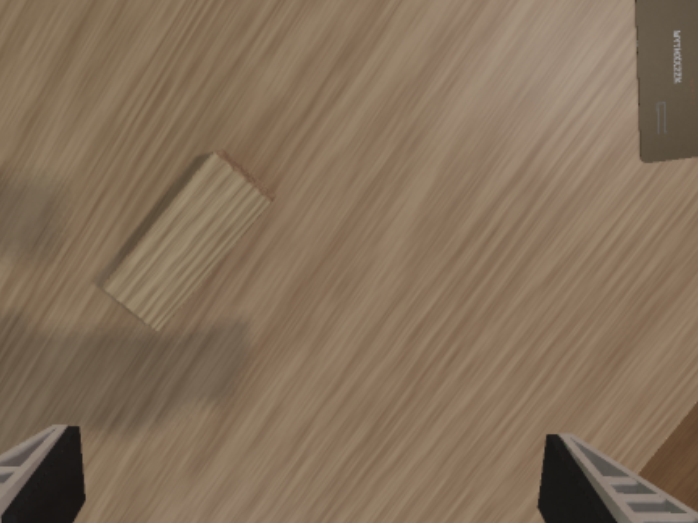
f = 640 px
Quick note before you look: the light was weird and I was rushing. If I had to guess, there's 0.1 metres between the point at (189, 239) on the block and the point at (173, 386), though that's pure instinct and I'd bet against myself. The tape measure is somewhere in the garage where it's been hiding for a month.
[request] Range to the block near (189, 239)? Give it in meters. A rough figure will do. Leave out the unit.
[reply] 0.27
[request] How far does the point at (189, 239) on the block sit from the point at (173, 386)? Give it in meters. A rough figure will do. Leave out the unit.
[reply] 0.08
